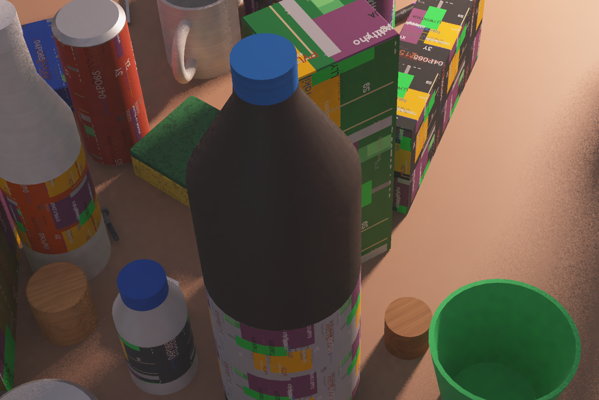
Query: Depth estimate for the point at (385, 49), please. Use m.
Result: I'd estimate 0.64 m.
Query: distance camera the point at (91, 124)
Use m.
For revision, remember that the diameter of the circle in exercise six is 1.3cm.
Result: Roughly 0.822 m.
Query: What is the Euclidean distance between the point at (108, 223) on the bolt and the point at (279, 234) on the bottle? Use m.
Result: 0.331 m or so.
